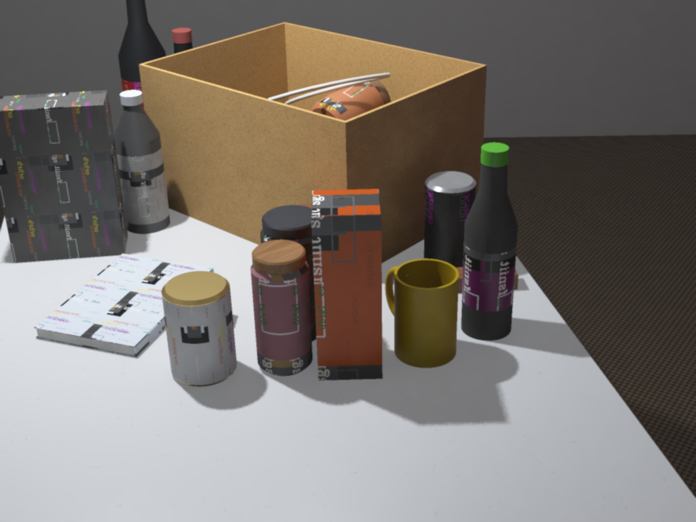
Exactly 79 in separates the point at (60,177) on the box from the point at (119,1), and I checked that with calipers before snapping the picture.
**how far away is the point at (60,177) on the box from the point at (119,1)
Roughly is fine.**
79 in

